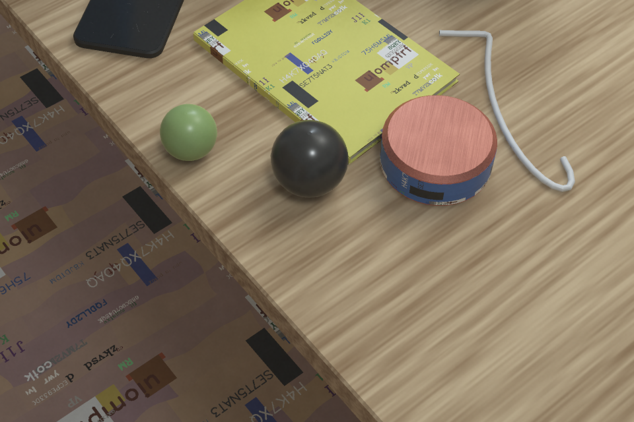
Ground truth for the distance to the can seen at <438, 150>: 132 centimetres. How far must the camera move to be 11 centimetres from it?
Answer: 121 centimetres.
